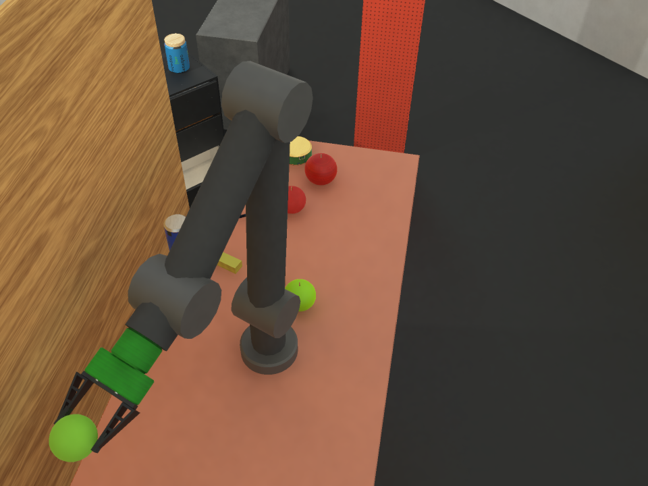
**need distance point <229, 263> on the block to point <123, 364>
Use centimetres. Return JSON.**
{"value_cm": 60.1}

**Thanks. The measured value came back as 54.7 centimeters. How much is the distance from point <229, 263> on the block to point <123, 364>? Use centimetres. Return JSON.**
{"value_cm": 54.7}

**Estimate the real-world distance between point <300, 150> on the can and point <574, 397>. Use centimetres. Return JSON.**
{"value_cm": 124.7}

